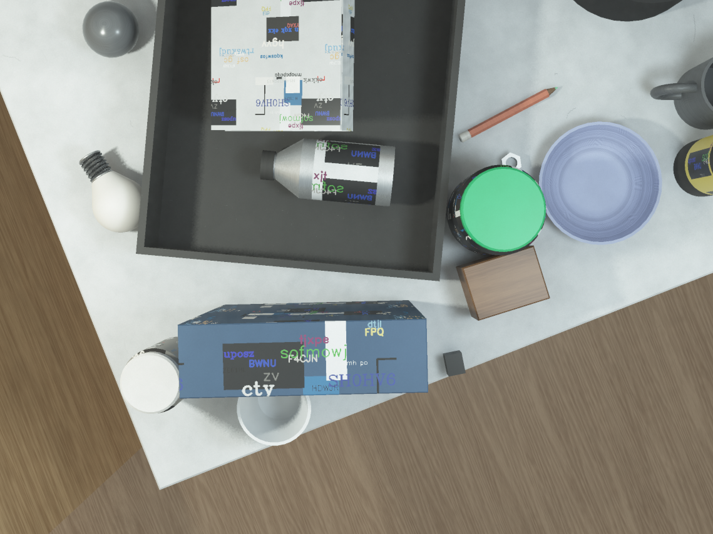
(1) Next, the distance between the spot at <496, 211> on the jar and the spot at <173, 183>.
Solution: 34.8 centimetres or so.
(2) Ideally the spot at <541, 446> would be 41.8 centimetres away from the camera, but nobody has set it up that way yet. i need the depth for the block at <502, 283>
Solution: It's 104.6 centimetres away.
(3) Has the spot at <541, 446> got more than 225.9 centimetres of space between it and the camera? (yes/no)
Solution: no
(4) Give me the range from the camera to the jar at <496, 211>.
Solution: It's about 98.8 centimetres away.
